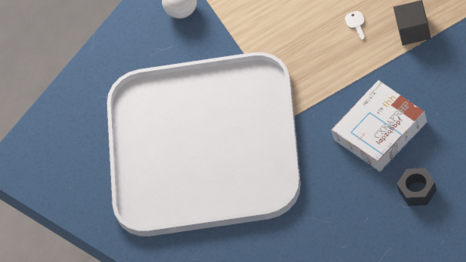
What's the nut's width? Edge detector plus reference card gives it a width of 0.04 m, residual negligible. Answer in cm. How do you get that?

True size = 4.0 cm, as given
No estimate is needed, so the answer is 4.0 cm.
